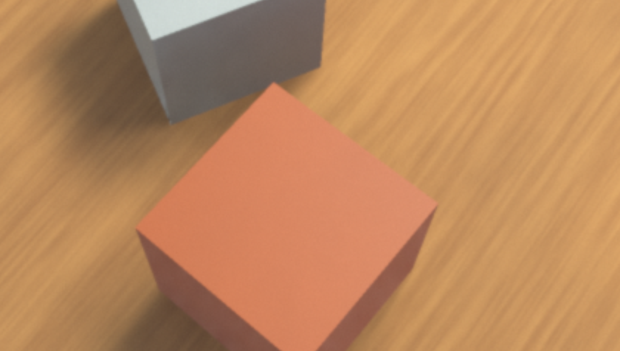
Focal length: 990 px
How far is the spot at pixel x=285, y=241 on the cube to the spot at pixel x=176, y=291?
Approx. 45 millimeters.

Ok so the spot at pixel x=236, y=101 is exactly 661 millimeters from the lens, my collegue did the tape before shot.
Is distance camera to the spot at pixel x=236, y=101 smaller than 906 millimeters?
Yes.

